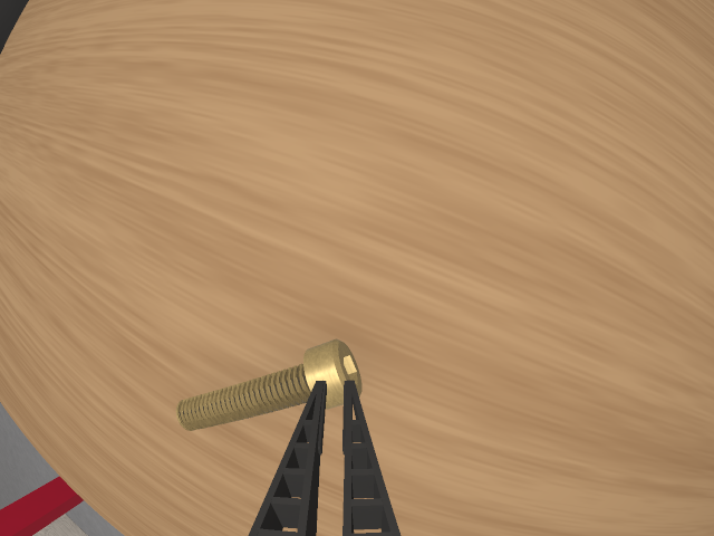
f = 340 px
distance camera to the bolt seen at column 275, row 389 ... 15.5 cm
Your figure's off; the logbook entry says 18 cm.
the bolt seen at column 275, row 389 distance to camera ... 18 cm
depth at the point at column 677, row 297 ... 16.3 cm
